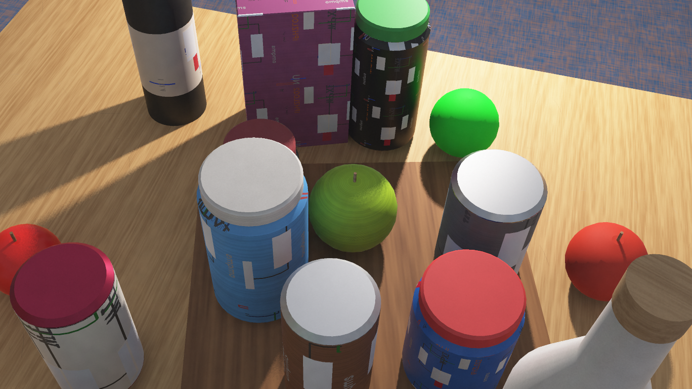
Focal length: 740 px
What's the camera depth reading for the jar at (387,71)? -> Approximately 64.4 cm.
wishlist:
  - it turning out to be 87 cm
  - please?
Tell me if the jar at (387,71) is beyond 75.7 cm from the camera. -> no
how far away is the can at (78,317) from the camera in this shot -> About 46.5 cm from the camera.
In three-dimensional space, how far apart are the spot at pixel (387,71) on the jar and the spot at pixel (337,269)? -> Somewhere around 22.4 cm.
